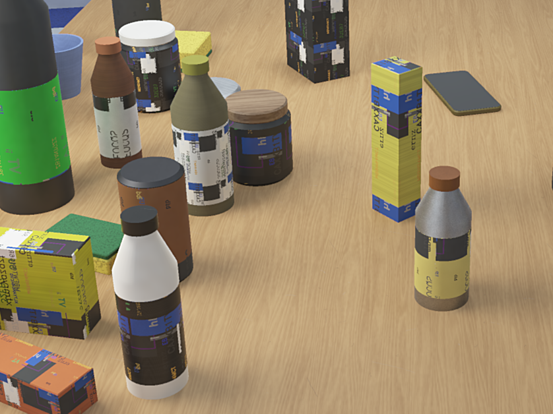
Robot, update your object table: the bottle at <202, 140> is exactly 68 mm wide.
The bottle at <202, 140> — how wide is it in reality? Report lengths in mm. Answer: 68 millimetres
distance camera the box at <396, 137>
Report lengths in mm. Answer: roughly 1237 millimetres
